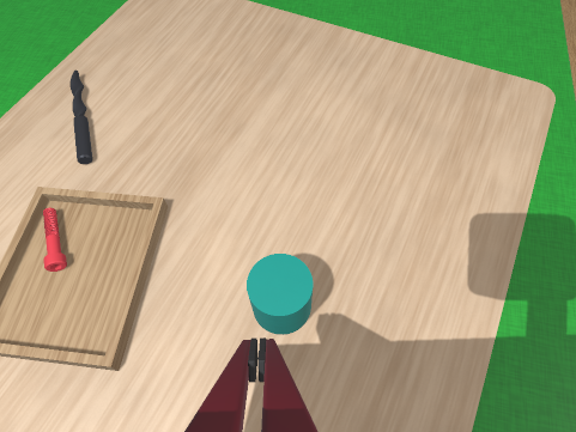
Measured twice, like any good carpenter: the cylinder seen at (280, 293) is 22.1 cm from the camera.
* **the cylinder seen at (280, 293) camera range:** 22.1 cm.
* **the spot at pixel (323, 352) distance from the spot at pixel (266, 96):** 20.5 cm.
